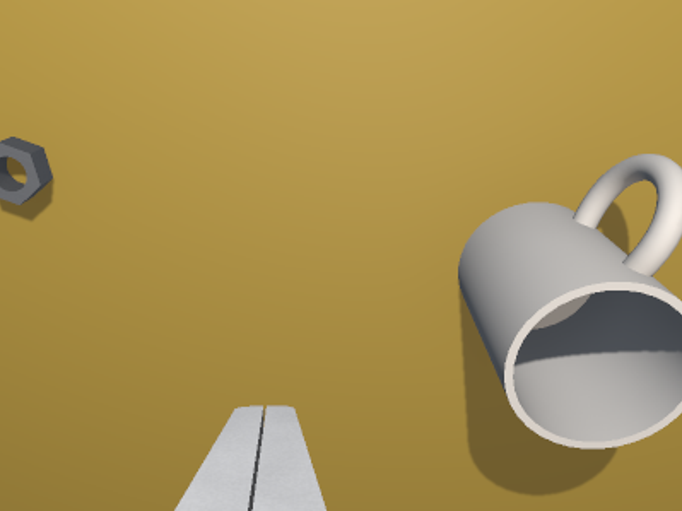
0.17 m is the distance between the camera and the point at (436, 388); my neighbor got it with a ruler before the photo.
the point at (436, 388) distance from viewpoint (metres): 0.17
